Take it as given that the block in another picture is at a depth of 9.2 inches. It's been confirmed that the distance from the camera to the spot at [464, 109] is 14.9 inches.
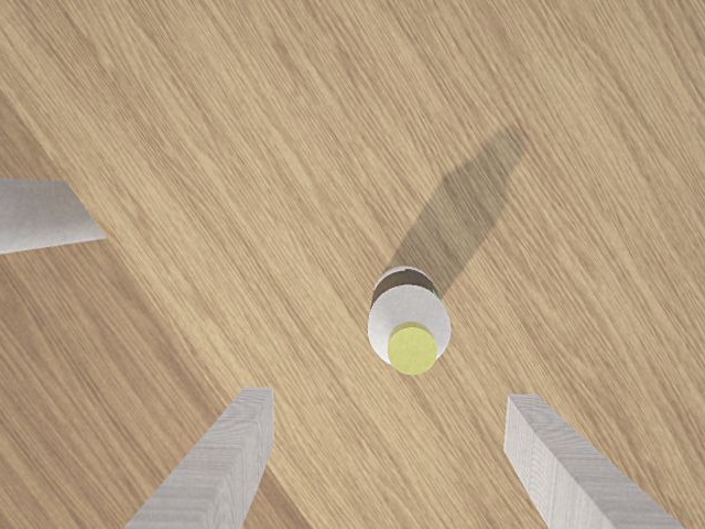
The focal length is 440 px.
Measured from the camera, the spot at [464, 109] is 14.9 inches away.
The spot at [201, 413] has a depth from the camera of 46.4 inches.
